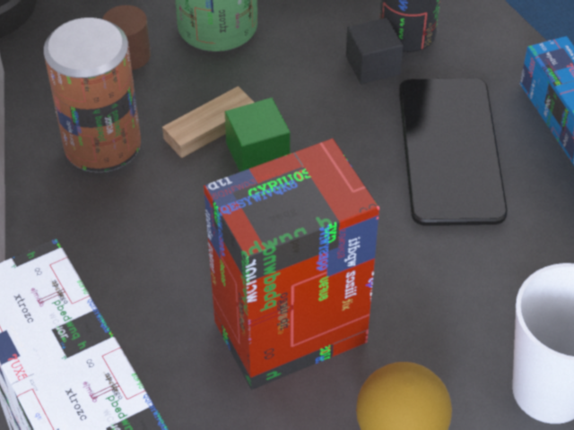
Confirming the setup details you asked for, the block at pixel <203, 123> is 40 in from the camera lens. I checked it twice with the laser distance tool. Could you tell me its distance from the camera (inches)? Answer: 40 in.
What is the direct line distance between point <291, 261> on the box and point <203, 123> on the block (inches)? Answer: About 10.3 in.
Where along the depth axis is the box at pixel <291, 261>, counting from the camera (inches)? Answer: About 30.9 in.
